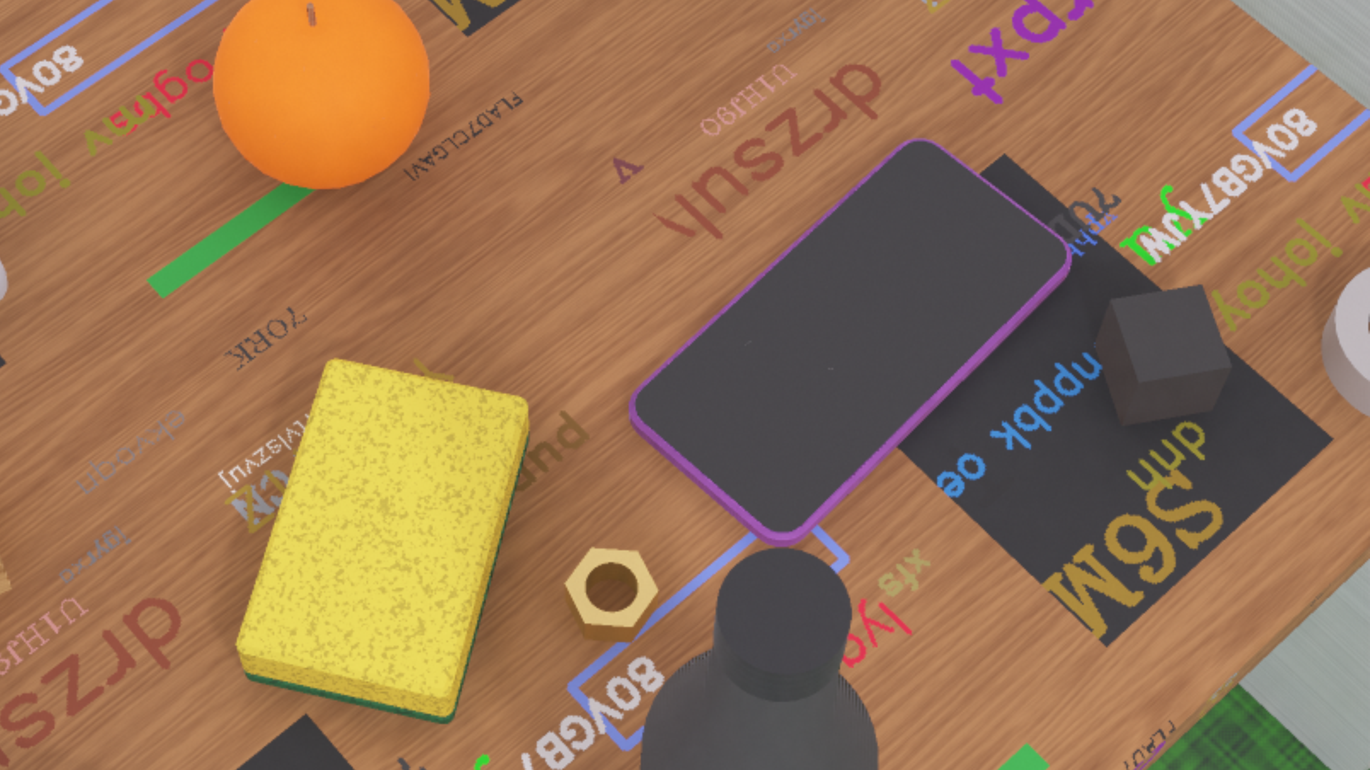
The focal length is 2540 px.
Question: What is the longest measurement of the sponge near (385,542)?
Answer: Probably 10.7cm.

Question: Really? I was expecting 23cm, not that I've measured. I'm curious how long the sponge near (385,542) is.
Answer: Around 10.7cm, longest side.

